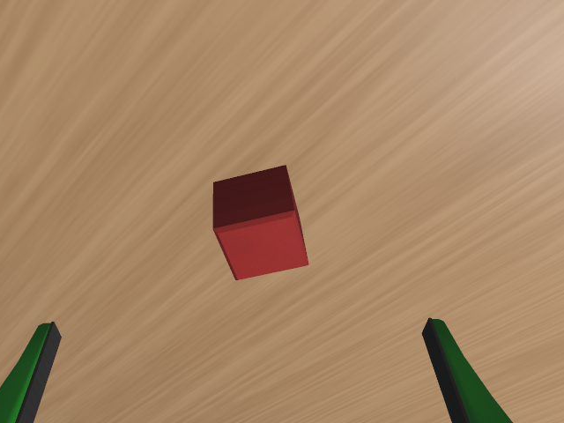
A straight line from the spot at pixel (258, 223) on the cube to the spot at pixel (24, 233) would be 9.9 centimeters long.
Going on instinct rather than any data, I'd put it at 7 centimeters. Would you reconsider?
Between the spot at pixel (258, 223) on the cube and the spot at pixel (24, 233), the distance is 9.9 centimeters.
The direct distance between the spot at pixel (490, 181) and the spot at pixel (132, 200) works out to 13.7 centimeters.
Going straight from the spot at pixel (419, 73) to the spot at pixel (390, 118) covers 1.7 centimeters.
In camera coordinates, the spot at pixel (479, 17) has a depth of 13.8 centimeters.
